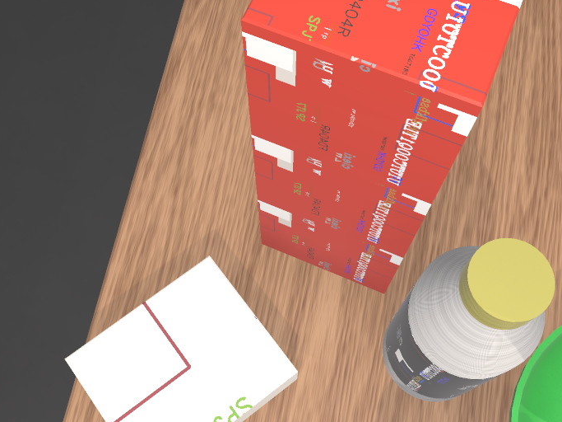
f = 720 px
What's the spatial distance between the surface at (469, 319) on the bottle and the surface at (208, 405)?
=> approximately 14.2 cm
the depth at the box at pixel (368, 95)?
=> approximately 21.6 cm
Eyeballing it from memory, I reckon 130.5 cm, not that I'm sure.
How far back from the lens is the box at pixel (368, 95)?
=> approximately 21.6 cm
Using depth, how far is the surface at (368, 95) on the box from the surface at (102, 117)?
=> approximately 98.2 cm
